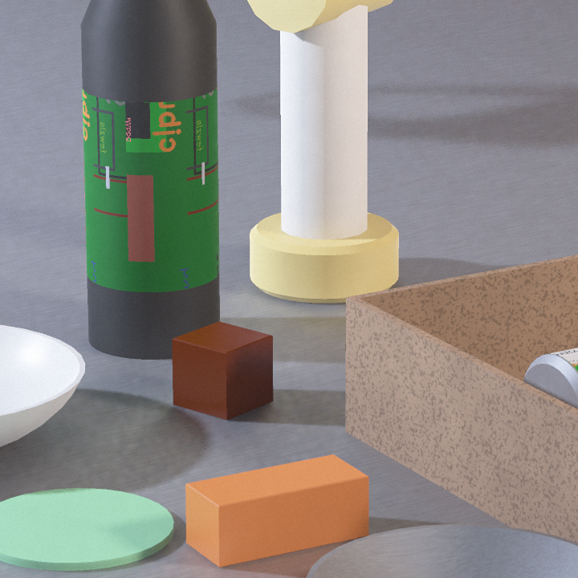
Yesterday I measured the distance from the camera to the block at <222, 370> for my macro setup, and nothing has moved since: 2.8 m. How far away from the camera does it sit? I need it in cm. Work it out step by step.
Depth = 280.0 cm (given)
So the depth is 280.0 cm.
